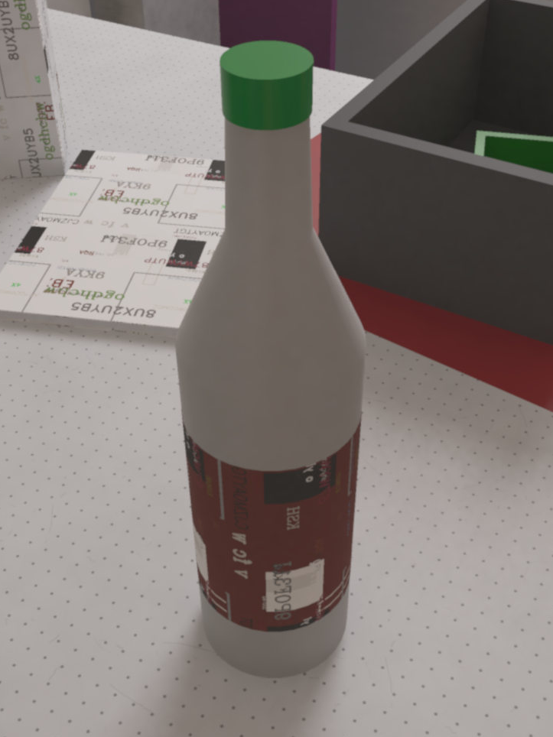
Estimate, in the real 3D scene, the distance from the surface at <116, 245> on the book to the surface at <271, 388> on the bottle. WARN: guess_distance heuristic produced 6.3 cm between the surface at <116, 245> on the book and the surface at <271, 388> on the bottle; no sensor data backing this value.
Estimated: 43 cm.
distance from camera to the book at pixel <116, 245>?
75.2 cm or so.
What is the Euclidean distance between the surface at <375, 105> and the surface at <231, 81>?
Looks like 41.9 cm.
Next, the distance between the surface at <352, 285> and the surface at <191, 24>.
Around 178 cm, point to point.
